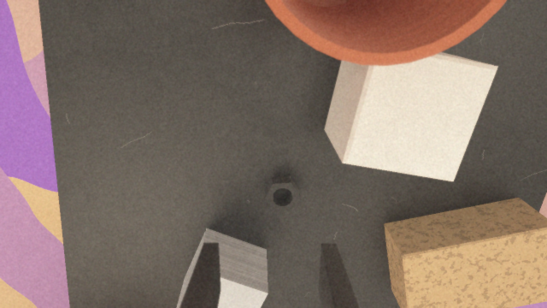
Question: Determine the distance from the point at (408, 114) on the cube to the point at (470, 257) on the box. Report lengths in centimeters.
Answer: They're about 9.3 centimeters apart.

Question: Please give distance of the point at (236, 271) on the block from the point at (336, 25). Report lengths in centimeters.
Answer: Somewhere around 12.6 centimeters.

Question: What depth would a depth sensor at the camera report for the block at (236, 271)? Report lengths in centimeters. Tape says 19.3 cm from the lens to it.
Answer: The stated value is 19.3 centimeters.

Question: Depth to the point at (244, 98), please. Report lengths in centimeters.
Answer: The depth is 19.1 centimeters.

